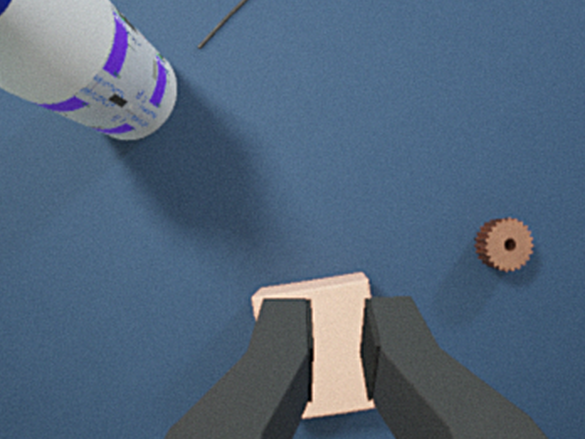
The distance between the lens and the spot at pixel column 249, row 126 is 30 cm.
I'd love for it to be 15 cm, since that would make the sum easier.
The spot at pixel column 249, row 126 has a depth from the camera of 30 cm.
